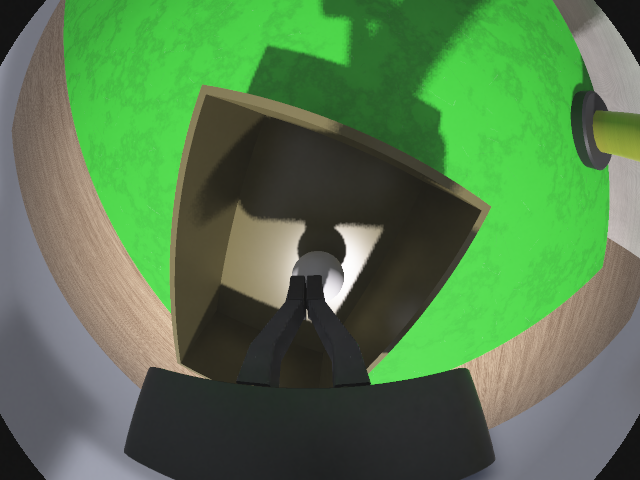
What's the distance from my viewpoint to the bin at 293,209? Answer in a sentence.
Relative to the camera, the bin at 293,209 sits at a depth of 17.3 cm.

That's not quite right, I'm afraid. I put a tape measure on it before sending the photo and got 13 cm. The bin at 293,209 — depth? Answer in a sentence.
The camera is separated from the bin at 293,209 by 13 cm.

